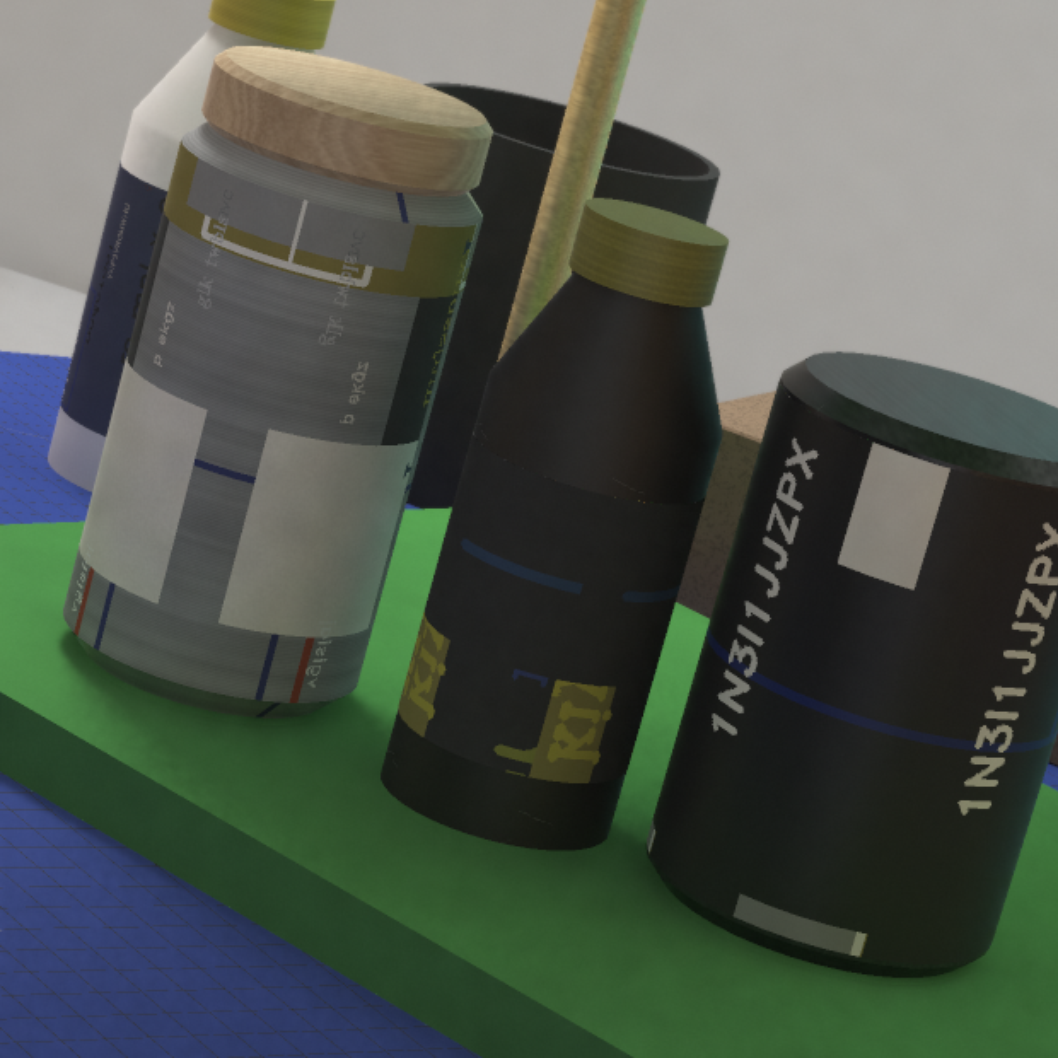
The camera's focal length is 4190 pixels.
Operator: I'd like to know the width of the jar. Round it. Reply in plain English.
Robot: Roughly 6 cm.
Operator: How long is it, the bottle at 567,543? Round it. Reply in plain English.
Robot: around 13 cm
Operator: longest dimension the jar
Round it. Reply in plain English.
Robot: 14 cm or so.
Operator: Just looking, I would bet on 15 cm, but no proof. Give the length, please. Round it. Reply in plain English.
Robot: 14 cm or so.
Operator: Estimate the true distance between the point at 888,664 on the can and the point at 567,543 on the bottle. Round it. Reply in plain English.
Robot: Looks like 7 cm.
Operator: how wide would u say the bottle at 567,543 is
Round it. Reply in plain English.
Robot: 5 cm, roughly.
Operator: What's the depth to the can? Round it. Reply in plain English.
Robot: It's about 81 cm away.
